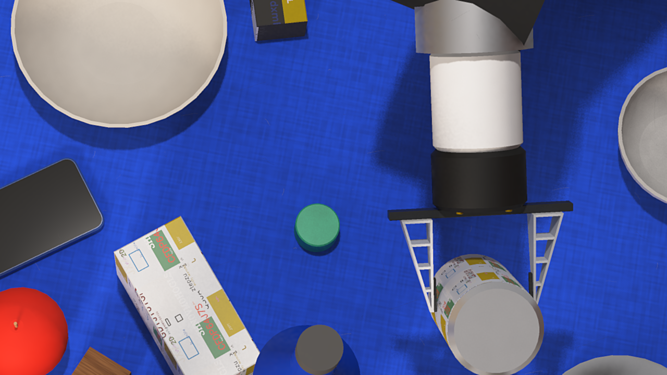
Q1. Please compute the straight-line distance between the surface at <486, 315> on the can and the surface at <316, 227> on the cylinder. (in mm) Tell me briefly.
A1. Somewhere around 290 millimetres.

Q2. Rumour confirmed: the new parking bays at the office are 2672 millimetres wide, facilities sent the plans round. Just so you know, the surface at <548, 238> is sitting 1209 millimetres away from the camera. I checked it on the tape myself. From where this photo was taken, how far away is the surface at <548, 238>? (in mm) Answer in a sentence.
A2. It's 1209 millimetres away.

